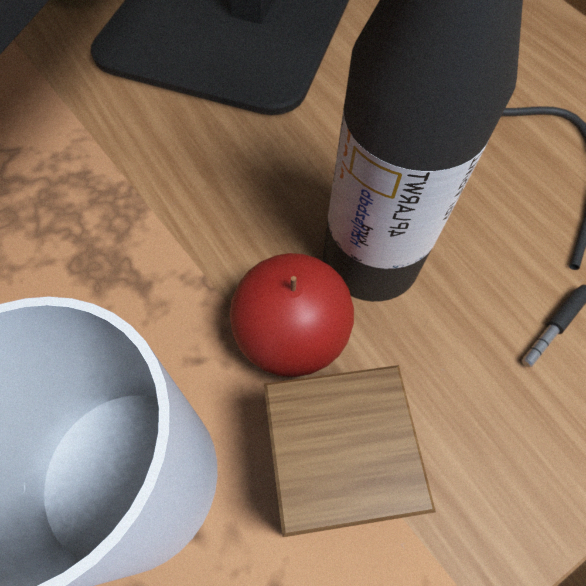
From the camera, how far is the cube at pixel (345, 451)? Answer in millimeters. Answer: 191
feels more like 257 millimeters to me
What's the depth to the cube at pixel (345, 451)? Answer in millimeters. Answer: 191
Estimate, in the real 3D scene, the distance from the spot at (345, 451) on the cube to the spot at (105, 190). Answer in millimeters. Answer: 230
